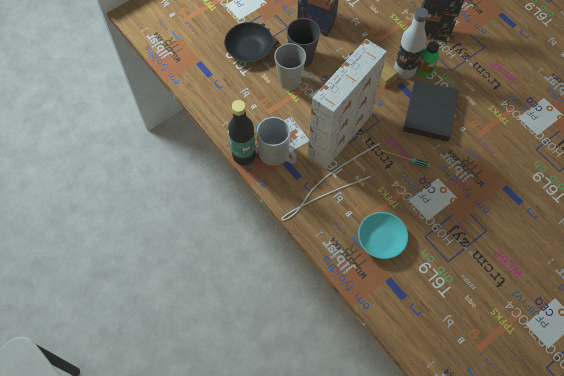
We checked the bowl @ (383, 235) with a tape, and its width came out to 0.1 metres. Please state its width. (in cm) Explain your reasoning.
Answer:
Real size ≈ 10.0 cm (from the question)
No estimate is needed, so the answer is 10.0 cm.
